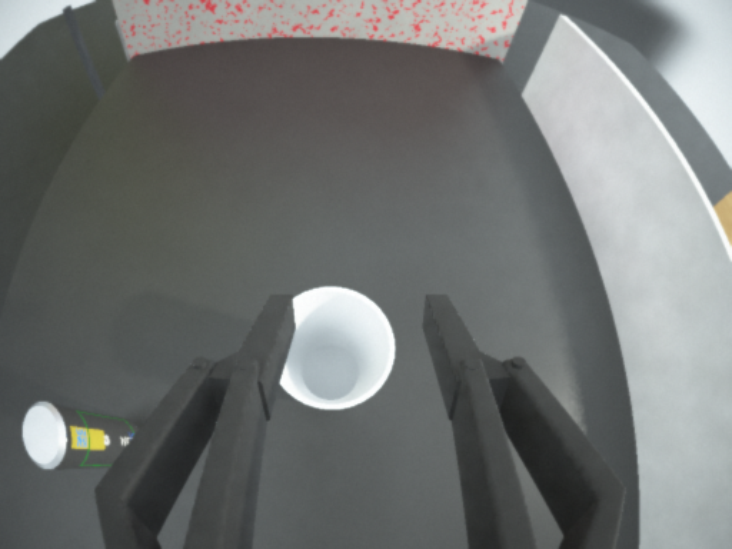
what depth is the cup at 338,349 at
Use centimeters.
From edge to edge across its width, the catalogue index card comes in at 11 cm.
34.8 cm

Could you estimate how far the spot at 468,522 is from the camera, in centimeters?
6.6 cm

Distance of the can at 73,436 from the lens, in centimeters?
17.4 cm

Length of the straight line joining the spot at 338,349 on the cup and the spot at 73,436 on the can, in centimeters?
26.1 cm

